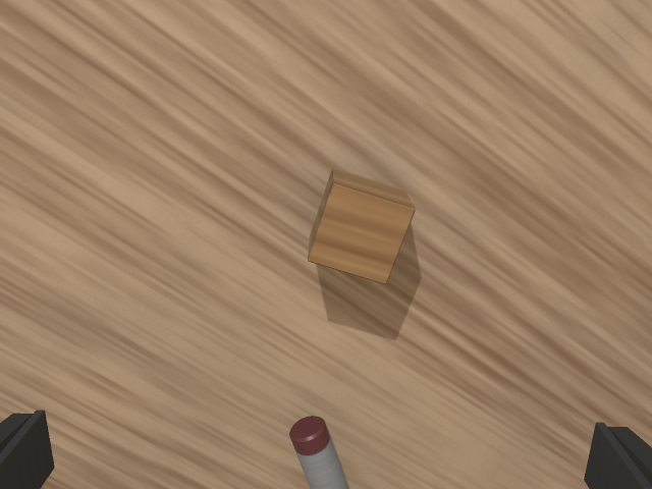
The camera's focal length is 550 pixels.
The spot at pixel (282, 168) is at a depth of 20.2 centimeters.
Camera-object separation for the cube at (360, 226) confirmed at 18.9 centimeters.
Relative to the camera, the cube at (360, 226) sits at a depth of 18.9 centimeters.
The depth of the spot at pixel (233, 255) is 22.4 centimeters.
